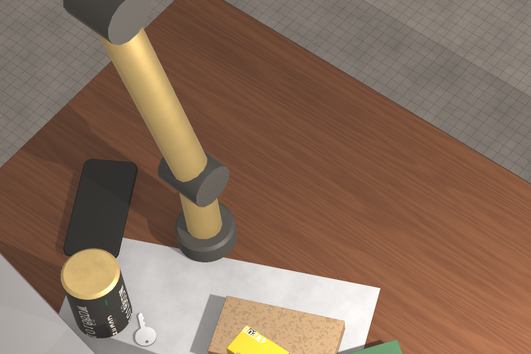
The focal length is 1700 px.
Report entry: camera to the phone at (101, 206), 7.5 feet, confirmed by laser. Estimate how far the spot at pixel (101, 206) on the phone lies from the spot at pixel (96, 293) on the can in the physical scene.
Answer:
0.7 feet.
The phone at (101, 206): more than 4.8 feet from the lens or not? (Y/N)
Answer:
Y.
